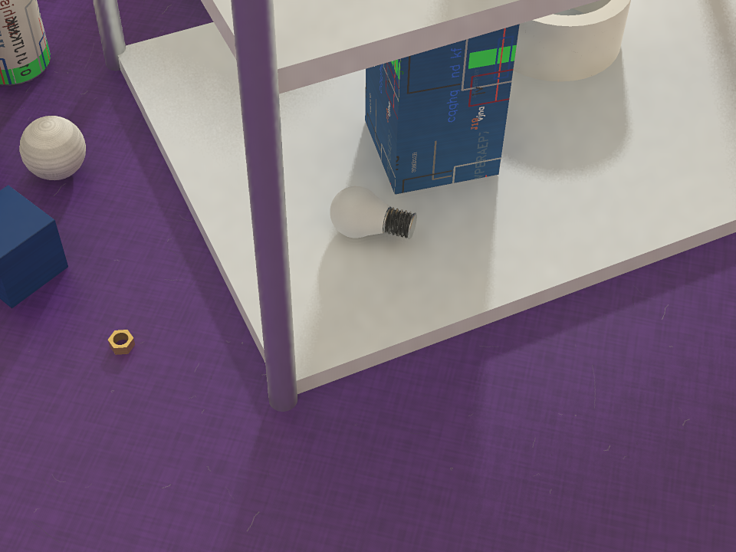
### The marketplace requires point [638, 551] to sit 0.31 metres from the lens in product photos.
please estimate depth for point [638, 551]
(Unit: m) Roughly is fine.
It's roughly 0.6 metres from the lens.

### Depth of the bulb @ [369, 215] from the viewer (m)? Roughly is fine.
Approximately 0.7 metres.

